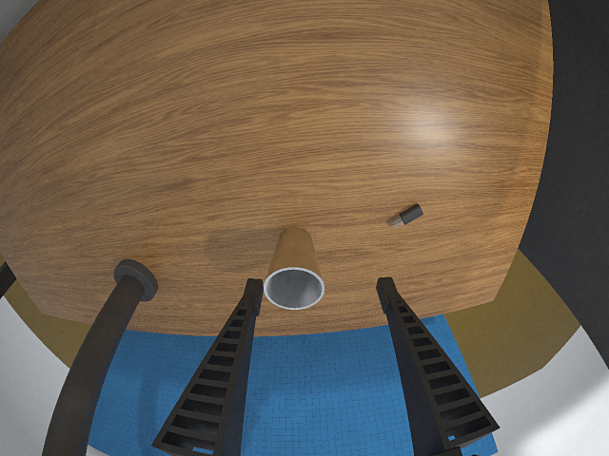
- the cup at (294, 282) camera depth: 0.317 m
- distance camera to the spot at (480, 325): 1.629 m
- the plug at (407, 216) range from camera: 0.319 m
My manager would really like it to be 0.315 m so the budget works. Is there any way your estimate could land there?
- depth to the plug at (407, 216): 0.319 m
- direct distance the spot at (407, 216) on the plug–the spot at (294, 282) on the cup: 0.173 m
